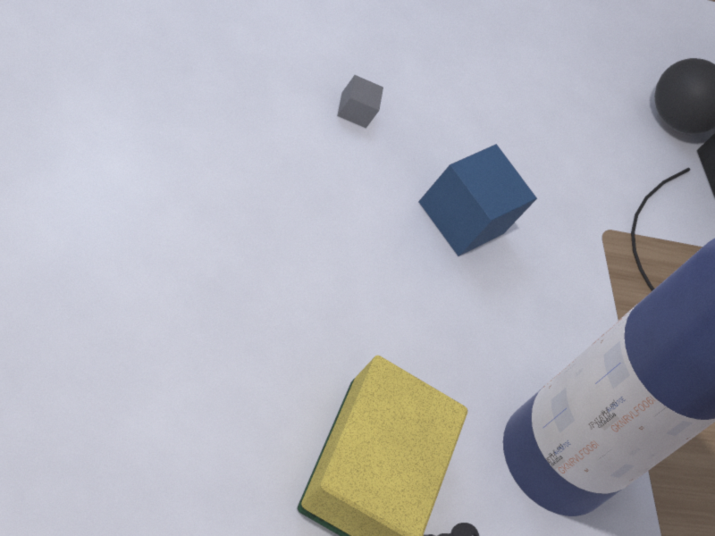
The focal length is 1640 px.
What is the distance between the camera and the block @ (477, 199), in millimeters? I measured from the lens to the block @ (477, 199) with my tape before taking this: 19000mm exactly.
It looks closer to 1175mm, so I'd double-check that 19000mm.
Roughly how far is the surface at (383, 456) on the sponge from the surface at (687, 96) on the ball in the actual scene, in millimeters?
The distance is about 474mm.
